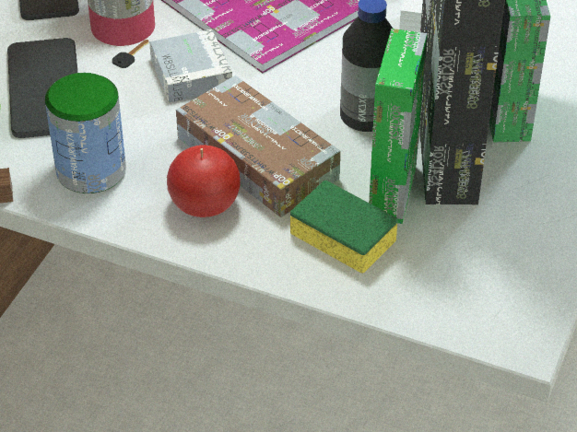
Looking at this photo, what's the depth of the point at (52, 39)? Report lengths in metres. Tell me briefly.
Its depth is about 1.73 metres.
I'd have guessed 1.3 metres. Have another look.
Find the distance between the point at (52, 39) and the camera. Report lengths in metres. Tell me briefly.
Its depth is about 1.73 metres.
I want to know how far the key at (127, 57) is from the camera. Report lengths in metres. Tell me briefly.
Roughly 1.71 metres.
